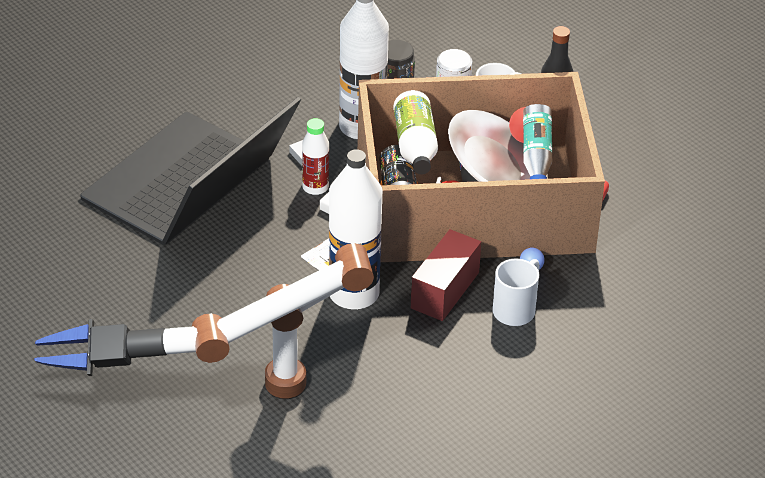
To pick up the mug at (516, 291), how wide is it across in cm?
7 centimeters
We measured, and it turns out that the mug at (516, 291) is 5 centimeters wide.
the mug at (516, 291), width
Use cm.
5 centimeters
